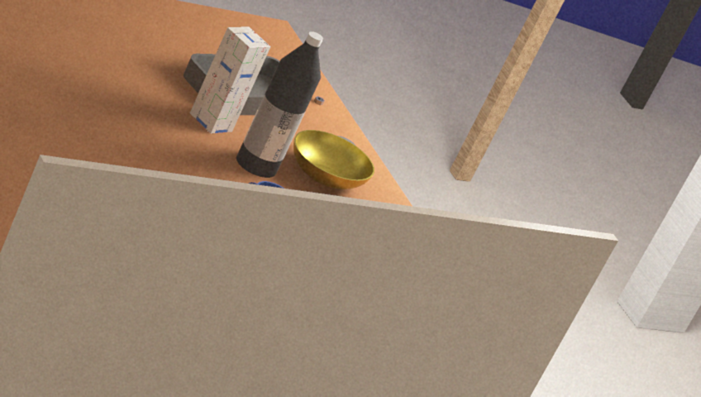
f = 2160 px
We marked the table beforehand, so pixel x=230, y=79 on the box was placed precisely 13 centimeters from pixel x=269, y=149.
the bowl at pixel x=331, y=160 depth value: 346 centimeters
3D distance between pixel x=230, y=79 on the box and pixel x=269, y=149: 13 centimeters
